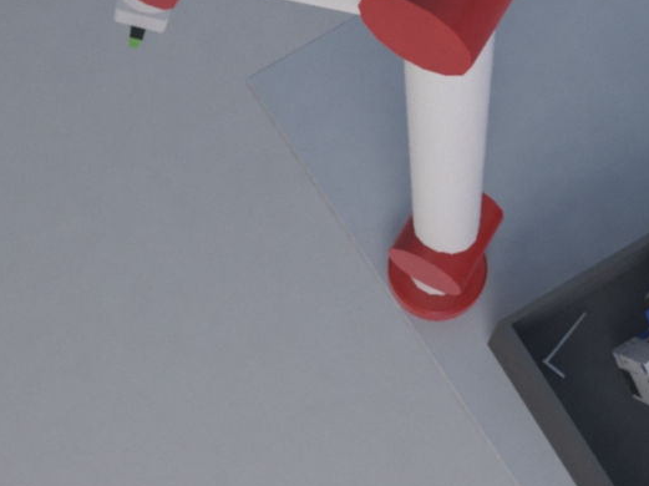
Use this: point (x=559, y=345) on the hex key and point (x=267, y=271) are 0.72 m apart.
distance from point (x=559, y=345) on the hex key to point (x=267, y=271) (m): 0.72
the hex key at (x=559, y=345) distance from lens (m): 1.11
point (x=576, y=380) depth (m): 1.11
